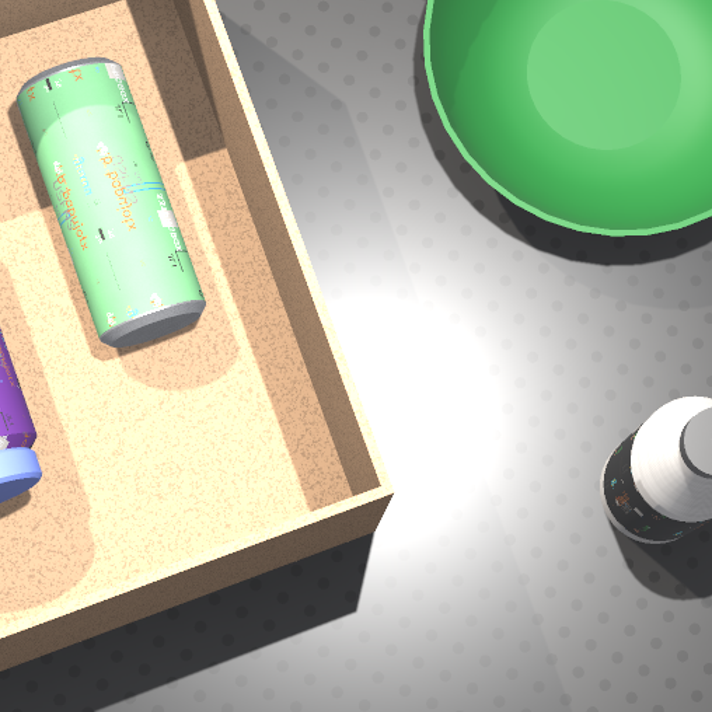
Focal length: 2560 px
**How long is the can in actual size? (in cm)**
About 13.8 cm

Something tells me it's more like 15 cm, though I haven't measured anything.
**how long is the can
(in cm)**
About 13.8 cm

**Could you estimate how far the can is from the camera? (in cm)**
About 121.4 cm

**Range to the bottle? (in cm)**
About 113.2 cm

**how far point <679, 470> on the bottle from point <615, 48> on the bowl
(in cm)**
About 28 cm

